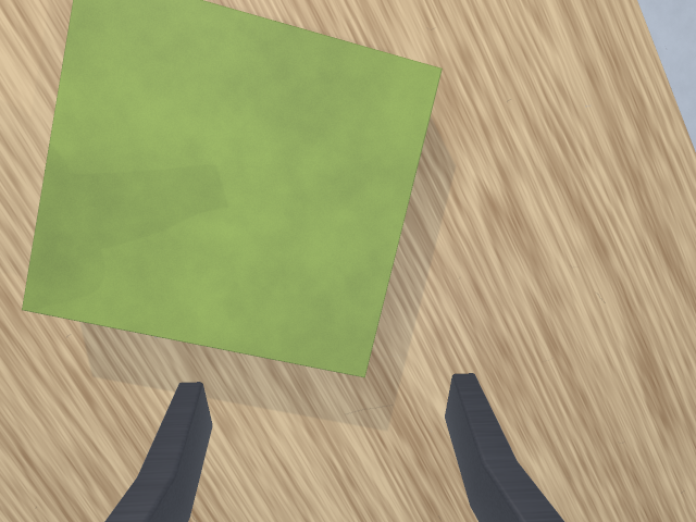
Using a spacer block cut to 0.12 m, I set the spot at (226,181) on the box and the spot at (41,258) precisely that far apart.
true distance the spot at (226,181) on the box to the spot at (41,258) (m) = 0.12
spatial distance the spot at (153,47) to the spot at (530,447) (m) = 0.41
